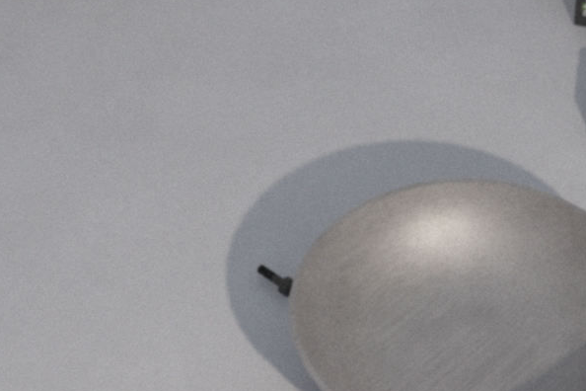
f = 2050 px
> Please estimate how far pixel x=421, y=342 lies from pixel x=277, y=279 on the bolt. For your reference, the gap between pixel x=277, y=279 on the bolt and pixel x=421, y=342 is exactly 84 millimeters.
84 millimeters
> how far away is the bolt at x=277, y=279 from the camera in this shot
1062 millimeters
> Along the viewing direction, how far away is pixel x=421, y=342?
1032 millimeters
